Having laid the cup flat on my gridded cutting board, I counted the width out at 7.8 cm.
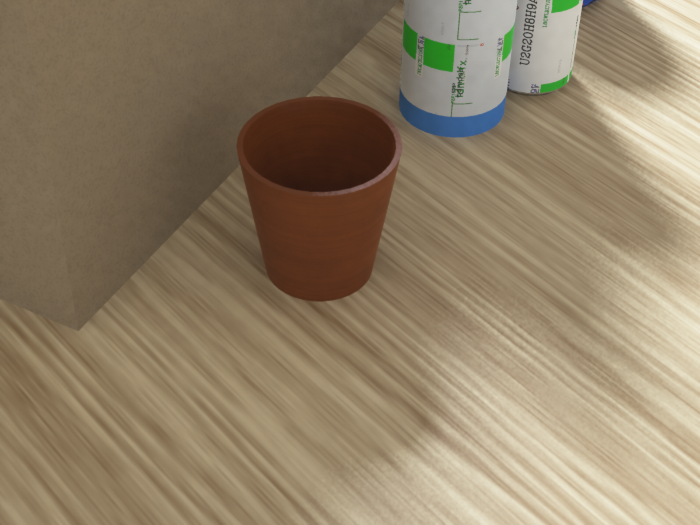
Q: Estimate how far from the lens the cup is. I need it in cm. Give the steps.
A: True size = 7.8 cm (your figure)
Opposite edges: (244, 179), (385, 214)
Size in pixels = sqrt((385 - 244)**2 + (214 - 179)**2) = 145 px
Focal length ~ 1310 px
Distance = focal length * true size / size in pixels = 1310 * 7.8 / 145 = 70.5 cm
